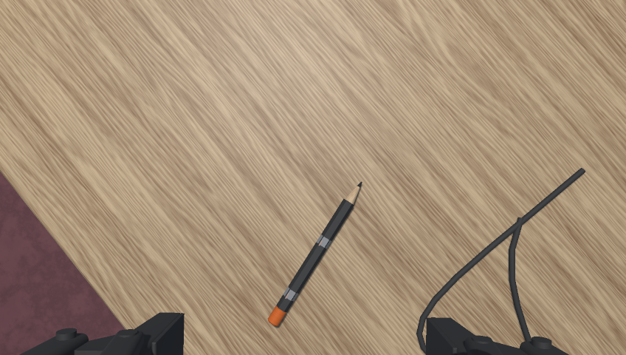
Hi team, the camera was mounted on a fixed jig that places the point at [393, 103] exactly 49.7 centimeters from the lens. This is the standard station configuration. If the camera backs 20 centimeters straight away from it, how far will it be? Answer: 69.7 centimeters
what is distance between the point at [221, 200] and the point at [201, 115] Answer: 9.9 centimeters
